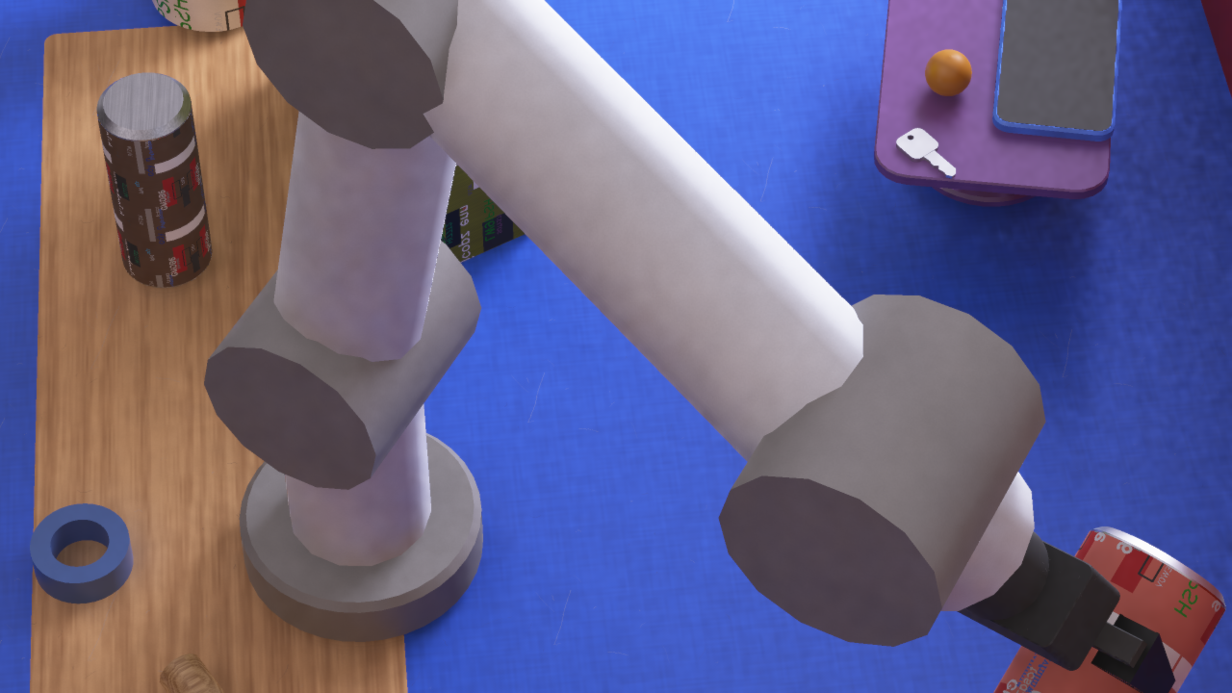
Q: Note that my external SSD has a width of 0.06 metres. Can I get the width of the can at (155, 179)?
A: The can at (155, 179) has a width of 0.05 metres.
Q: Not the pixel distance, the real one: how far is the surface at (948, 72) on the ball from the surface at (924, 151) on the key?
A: The 3D distance between the surface at (948, 72) on the ball and the surface at (924, 151) on the key comes to 0.05 metres.
